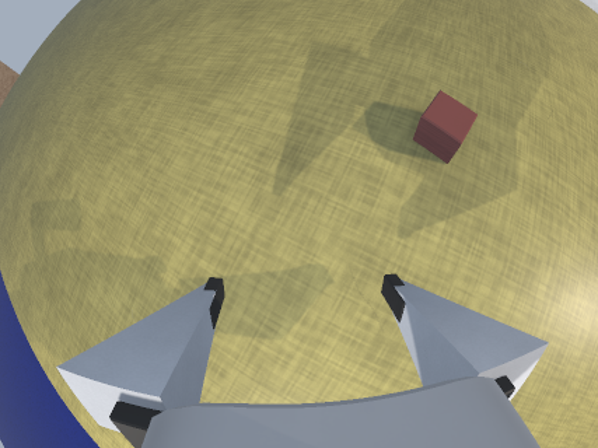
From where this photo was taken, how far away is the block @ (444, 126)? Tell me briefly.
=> Close to 4.6 inches.
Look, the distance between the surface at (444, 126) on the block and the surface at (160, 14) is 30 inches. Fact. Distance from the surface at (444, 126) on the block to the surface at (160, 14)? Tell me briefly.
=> The answer is 30 inches.
